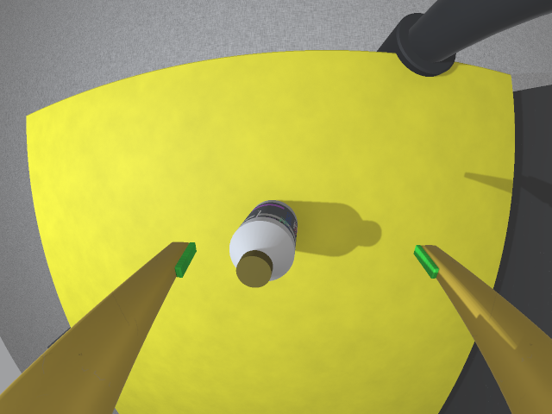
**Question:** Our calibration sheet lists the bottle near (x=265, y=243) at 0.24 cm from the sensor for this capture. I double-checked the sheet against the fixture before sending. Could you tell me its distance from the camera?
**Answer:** I think there's been a mix-up: it looks like 0.24 metres, not 0.24 cm.

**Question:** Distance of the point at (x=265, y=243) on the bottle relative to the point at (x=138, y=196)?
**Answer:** 0.24 metres

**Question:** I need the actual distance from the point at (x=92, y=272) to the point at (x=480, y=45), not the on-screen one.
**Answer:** 1.81 metres

